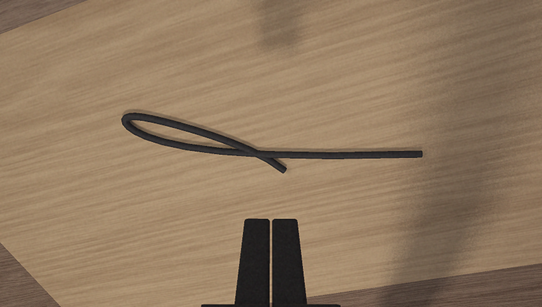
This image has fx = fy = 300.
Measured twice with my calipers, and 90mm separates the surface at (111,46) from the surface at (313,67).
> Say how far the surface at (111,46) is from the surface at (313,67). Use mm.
90mm
